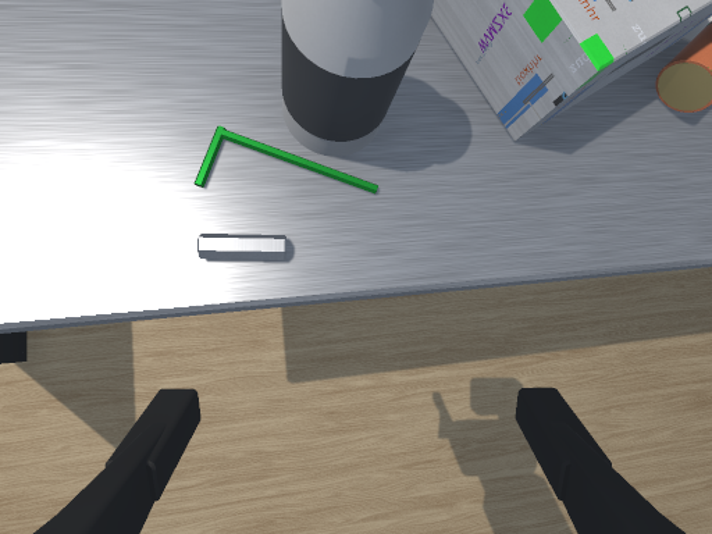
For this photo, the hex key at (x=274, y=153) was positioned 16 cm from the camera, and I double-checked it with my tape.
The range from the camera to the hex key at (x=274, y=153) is 16 cm.
